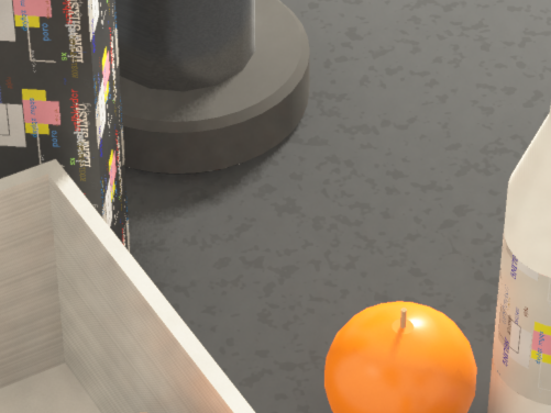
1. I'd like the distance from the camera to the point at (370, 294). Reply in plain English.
Measured from the camera, the point at (370, 294) is 1.12 m away.
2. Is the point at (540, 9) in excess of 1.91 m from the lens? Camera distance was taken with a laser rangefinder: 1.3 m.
No
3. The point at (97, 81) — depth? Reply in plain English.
The depth of the point at (97, 81) is 1.01 m.
